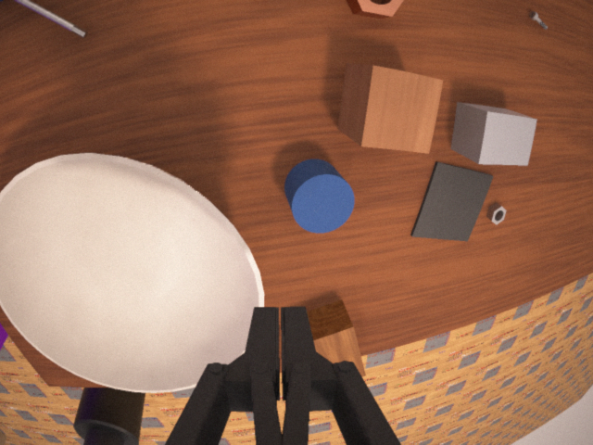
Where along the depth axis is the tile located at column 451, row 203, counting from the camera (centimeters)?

Approximately 24.6 cm.

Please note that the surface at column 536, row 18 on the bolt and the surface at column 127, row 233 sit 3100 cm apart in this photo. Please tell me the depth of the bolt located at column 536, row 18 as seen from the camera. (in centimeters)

Looks like 17.7 cm.

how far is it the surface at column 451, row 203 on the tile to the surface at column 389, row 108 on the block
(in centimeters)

Around 12.2 cm.

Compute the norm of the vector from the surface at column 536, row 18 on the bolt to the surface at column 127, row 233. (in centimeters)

That 3100 cm doesn't fit this picture. I'd estimate 35.1 cm.

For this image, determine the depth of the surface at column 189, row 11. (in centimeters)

Maybe 15.5 cm.

